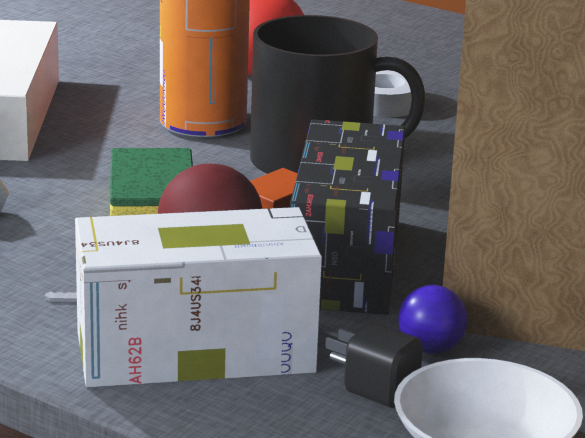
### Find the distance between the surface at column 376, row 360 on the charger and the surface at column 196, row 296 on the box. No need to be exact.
10 centimetres

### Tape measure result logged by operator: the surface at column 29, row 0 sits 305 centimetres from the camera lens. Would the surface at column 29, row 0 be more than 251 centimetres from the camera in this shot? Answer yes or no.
Yes

